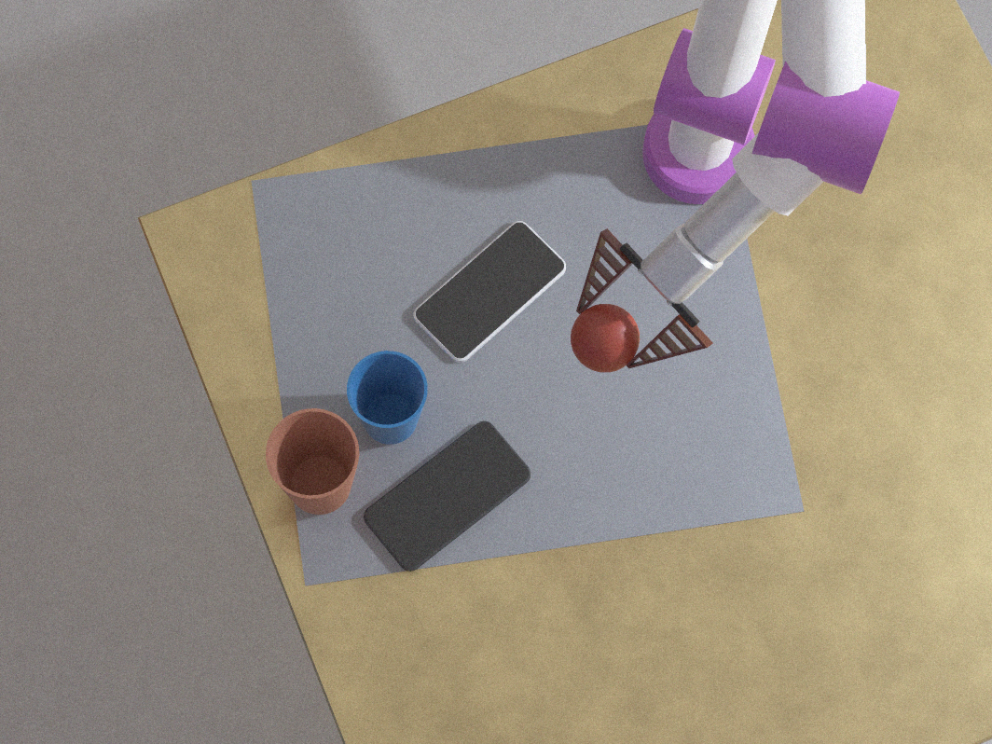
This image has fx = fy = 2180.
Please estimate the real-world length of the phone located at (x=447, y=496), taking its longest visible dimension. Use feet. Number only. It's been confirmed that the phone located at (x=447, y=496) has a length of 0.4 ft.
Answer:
0.4
